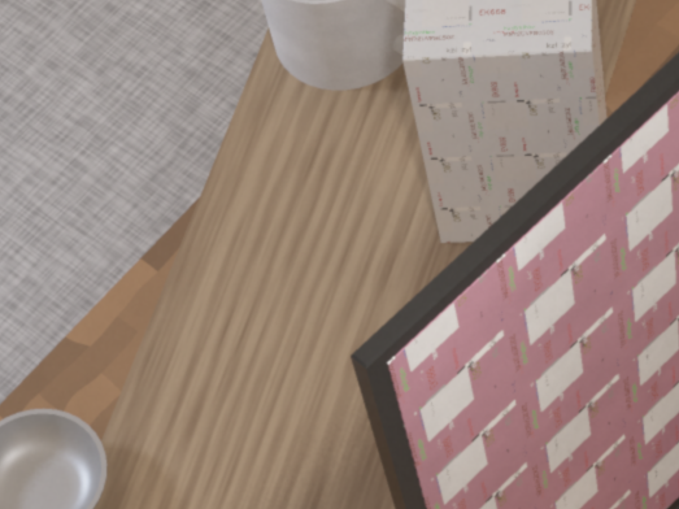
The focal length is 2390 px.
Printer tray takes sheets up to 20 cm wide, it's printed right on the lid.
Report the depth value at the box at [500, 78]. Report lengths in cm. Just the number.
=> 122.9
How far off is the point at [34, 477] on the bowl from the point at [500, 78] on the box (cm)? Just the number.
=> 34.5
